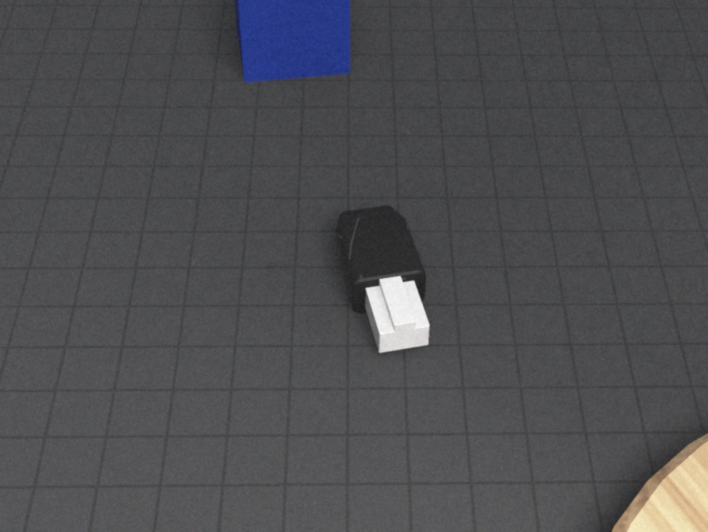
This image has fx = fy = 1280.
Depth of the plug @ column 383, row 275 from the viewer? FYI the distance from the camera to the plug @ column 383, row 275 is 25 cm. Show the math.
Depth ≈ 25.0 cm (your figure)
So the depth is 25.0 cm.
